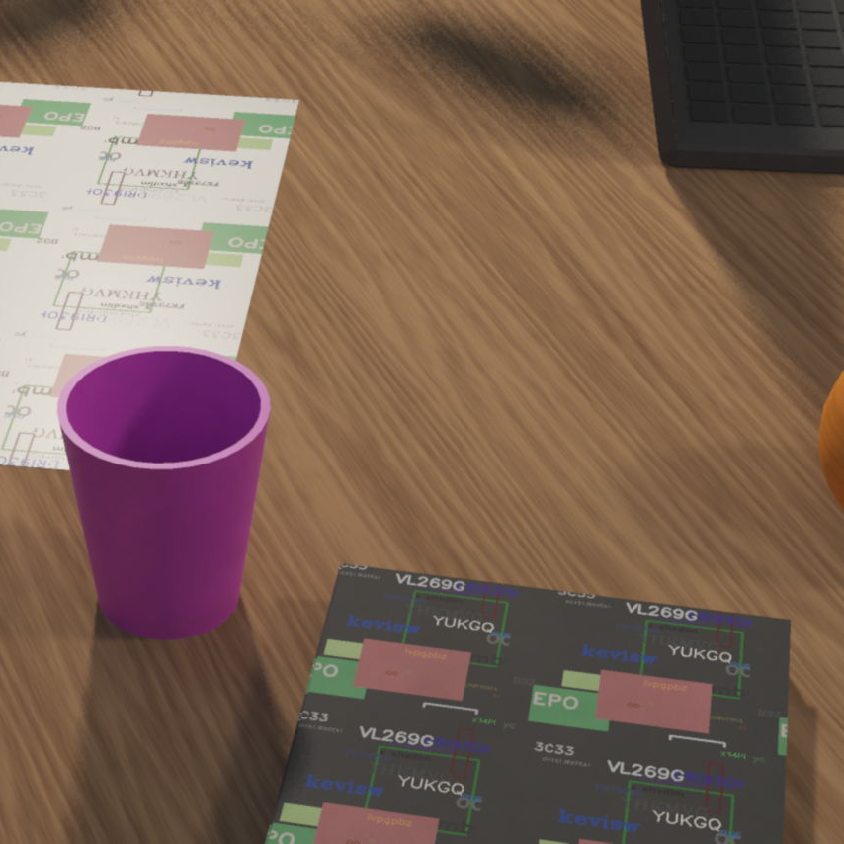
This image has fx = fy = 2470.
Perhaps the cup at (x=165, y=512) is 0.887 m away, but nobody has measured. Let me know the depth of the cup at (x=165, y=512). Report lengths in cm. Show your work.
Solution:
Actual size: about 9.8 cm
Endpoints: (150, 347), (212, 628)
Size in pixels = sqrt((212 - 150)^2 + (628 - 347)^2) = 288 px
Distance = focal length * actual size / size in pixels = 2470 * 9.8 / 288 = 84.0 cm
